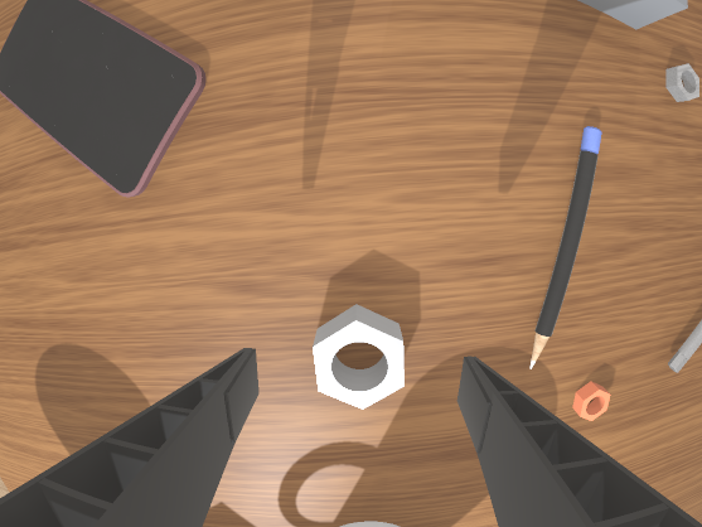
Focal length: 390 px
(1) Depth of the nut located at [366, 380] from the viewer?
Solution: about 6.9 inches
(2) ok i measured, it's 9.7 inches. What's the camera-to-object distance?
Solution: 9.7 inches
